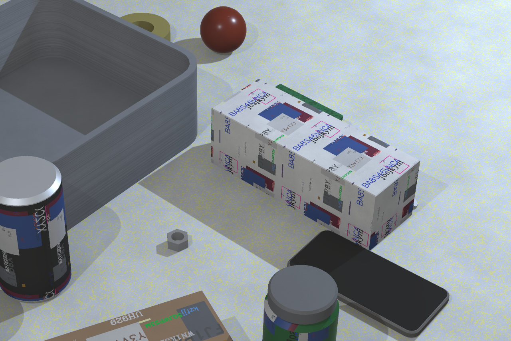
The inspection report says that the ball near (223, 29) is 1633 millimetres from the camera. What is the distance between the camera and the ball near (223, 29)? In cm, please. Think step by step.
Depth = 163.3 cm (given)
Answer: 163.3 cm
